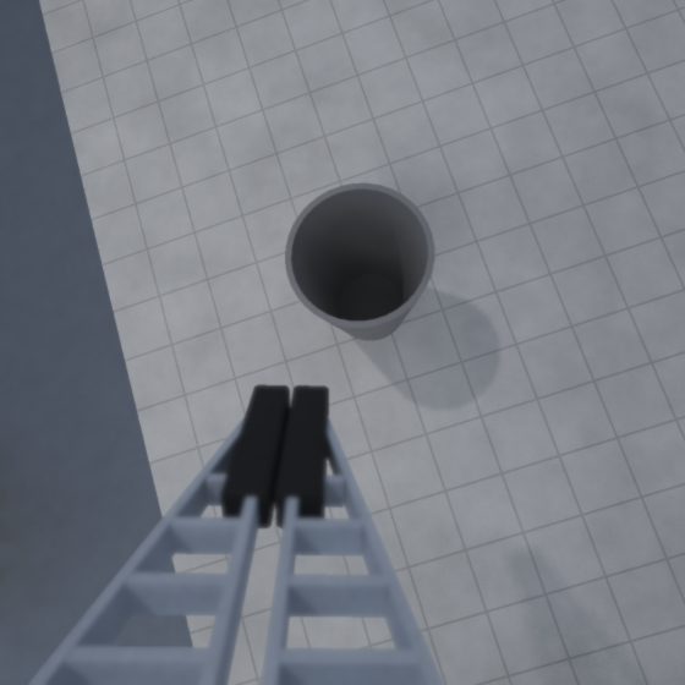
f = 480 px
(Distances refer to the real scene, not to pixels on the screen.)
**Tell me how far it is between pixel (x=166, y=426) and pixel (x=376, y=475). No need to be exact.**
6 inches

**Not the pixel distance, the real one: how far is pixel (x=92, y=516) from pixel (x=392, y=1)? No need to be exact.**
47 inches

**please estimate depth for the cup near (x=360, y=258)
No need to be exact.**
12 inches

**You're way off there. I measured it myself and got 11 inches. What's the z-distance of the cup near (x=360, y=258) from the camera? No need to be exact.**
11 inches

